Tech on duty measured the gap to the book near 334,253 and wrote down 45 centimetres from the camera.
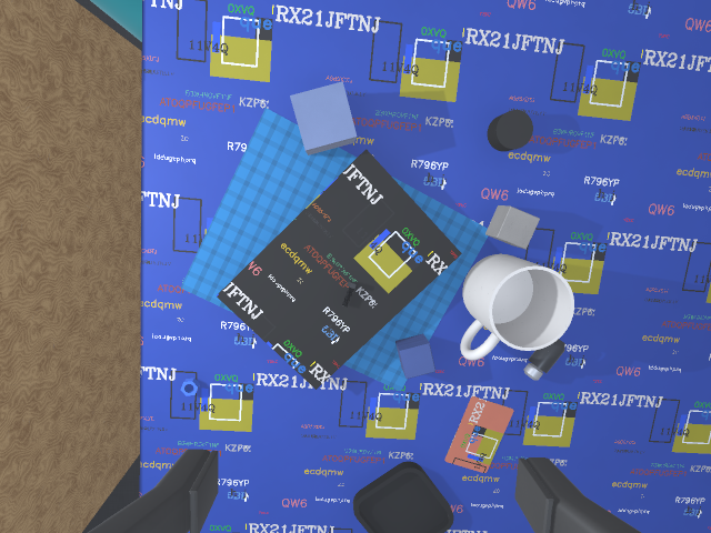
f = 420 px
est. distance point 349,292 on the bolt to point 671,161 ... 39.5 centimetres
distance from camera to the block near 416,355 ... 46.5 centimetres
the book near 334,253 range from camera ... 45 centimetres
